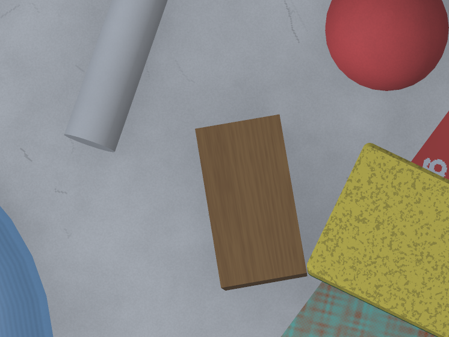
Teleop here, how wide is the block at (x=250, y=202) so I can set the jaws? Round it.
about 4 centimeters

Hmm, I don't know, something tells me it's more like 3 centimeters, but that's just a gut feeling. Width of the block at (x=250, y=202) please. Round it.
about 4 centimeters

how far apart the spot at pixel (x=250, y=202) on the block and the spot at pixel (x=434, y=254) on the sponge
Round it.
about 9 centimeters

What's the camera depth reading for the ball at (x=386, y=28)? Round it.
about 58 centimeters

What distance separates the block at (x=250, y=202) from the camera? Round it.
about 60 centimeters

